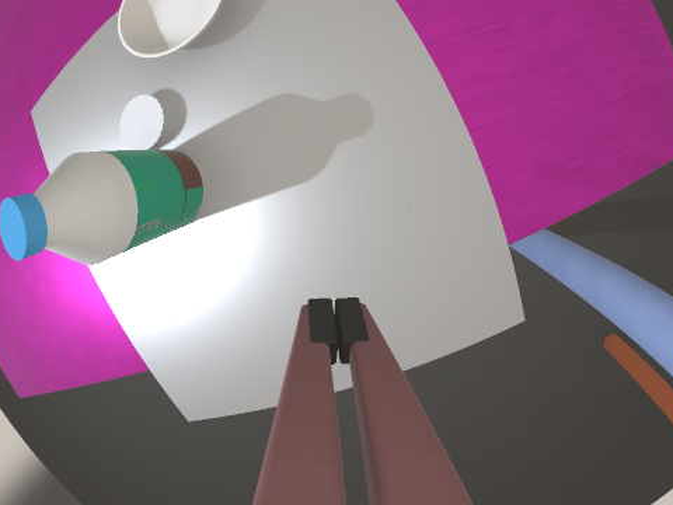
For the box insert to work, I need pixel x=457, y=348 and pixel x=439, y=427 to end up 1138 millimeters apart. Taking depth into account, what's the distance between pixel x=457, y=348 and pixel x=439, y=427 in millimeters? 1165 millimeters
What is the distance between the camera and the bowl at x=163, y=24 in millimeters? 195 millimeters
